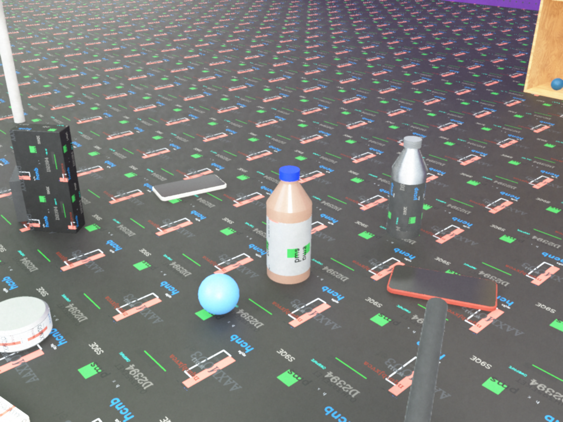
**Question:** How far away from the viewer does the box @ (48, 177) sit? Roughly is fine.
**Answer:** 101 cm

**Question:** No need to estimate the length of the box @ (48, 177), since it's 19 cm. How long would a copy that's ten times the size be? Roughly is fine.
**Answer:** 190 cm

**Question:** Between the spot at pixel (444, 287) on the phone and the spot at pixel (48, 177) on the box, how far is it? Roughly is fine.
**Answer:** 66 cm

